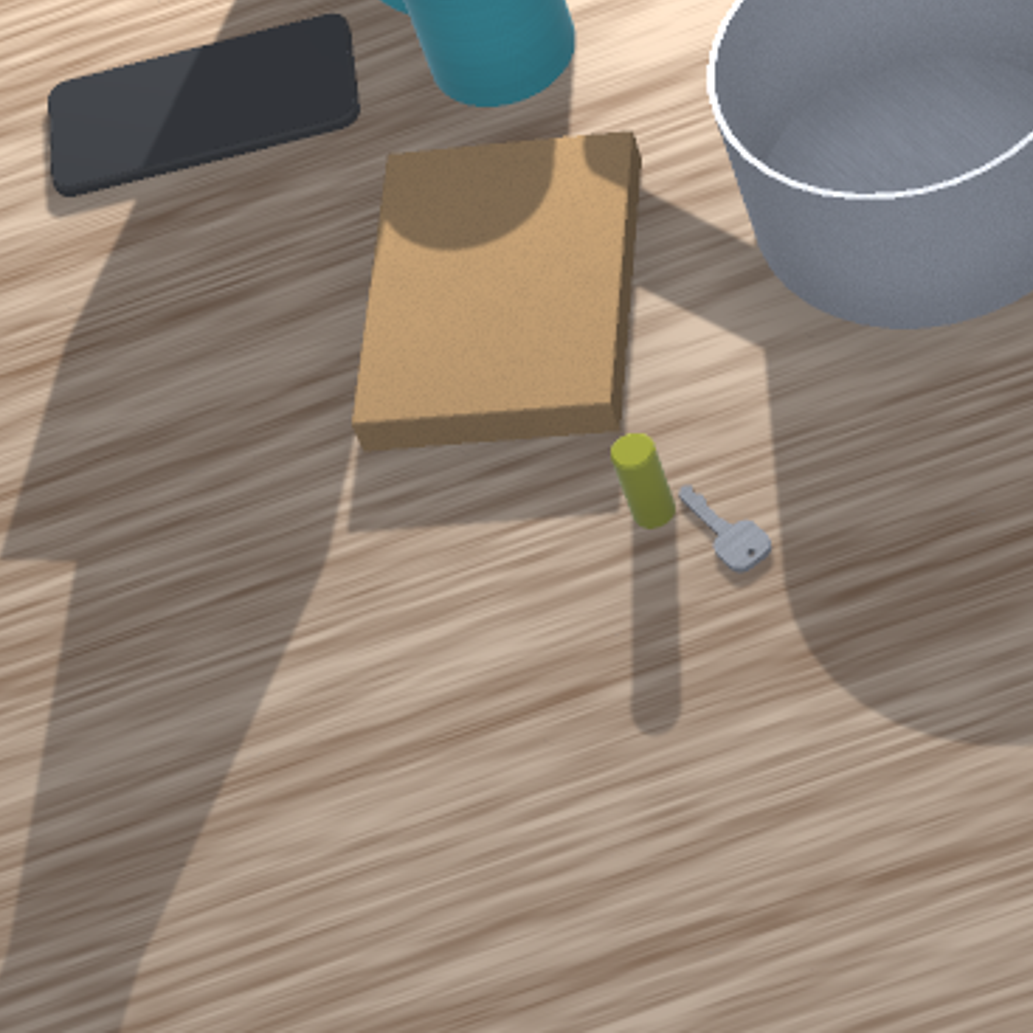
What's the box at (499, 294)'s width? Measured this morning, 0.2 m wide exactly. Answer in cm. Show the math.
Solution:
Actual size = 20.0 cm (as stated)
No estimate is needed, so the answer is 20.0 cm.
